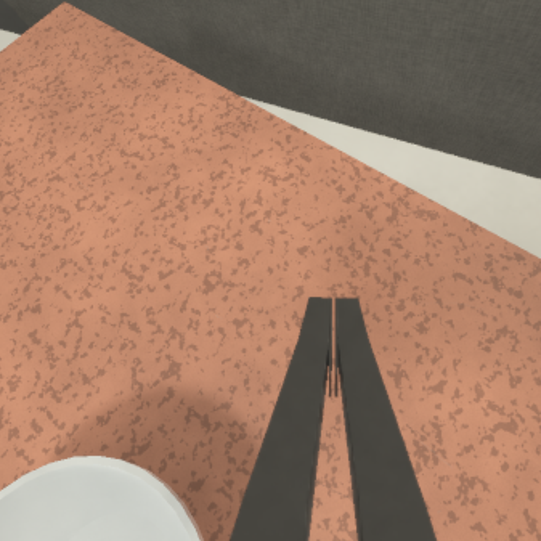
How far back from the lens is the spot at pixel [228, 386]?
22 cm
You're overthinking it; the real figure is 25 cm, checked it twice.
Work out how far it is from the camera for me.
25 cm
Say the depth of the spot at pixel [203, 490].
24 cm
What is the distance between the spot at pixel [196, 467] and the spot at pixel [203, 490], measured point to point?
1 cm
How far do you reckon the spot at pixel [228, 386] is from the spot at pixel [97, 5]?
83 cm
